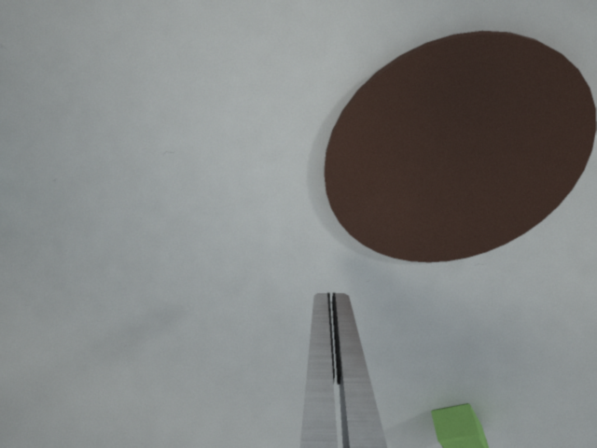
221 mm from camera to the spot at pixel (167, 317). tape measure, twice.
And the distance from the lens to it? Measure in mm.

221

